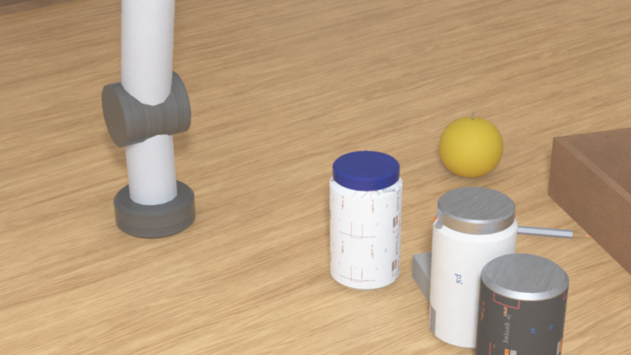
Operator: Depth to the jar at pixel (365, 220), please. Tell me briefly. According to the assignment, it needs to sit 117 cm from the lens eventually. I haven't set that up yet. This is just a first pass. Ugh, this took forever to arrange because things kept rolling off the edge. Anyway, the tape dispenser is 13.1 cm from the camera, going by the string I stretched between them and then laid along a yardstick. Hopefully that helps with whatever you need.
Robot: About 107 cm from the camera.
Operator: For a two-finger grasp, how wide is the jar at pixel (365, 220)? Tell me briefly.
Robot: 7.1 cm wide.
